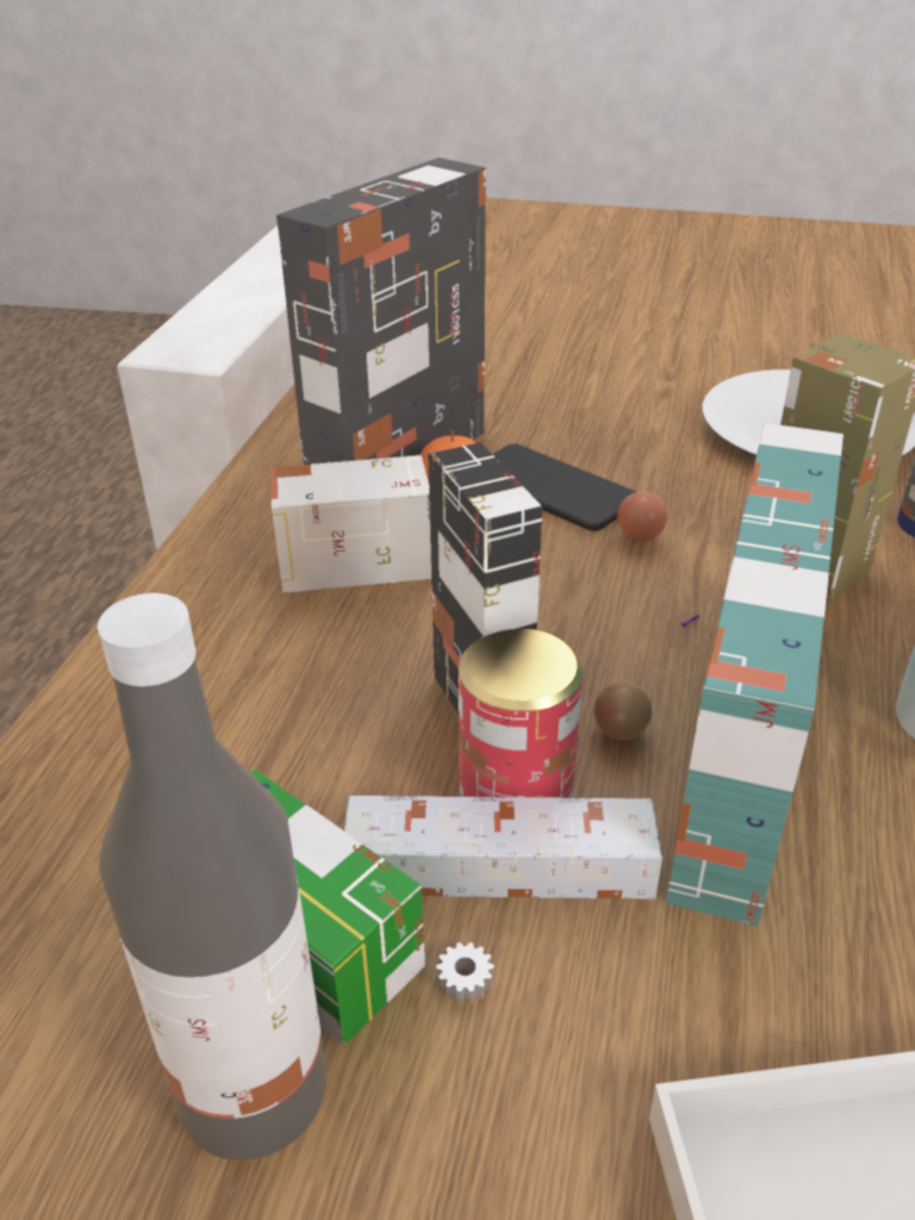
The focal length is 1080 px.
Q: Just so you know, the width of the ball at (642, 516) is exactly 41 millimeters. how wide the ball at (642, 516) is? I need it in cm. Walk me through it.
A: True span = 4.1 cm, as given
No estimate is needed, so the answer is 4.1 cm.
